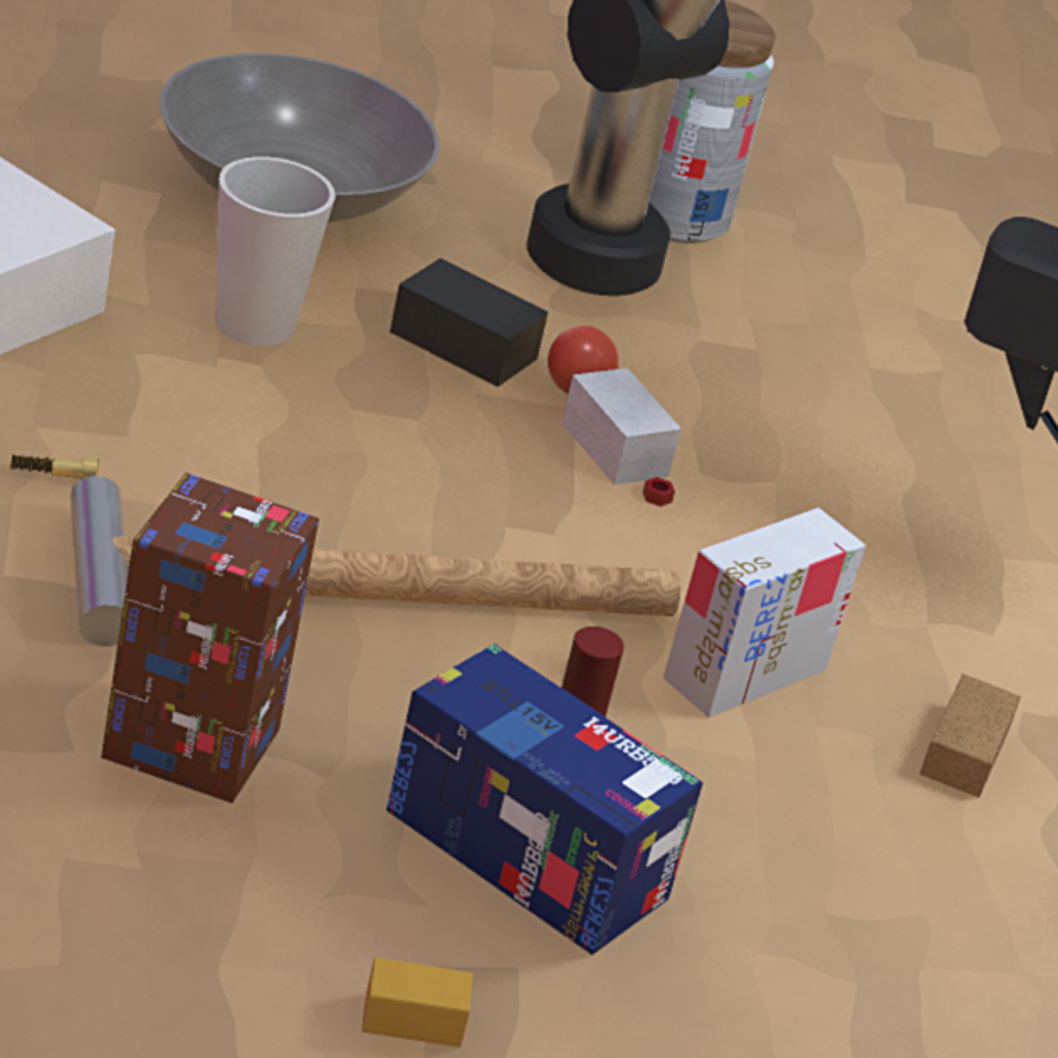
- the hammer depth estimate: 1.61 m.
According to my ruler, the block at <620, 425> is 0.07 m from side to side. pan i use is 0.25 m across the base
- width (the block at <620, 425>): 0.07 m.
